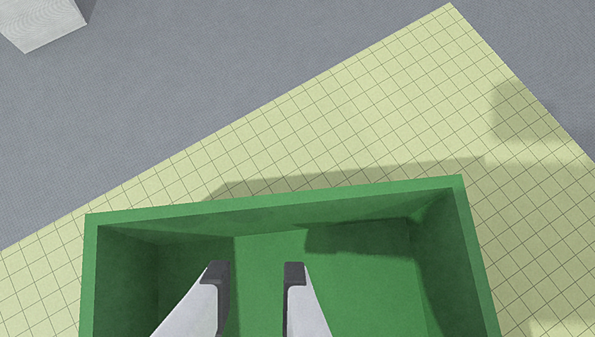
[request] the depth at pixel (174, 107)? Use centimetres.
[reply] The depth is 128.4 cm.
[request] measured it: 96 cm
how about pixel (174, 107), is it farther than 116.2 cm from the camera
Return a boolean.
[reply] False
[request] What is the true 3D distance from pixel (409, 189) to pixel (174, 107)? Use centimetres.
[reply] I get 92.3 cm.
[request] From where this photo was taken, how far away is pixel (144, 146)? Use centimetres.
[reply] The camera is 92.8 cm from pixel (144, 146).
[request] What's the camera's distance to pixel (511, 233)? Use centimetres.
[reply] Depth: 16.6 cm.
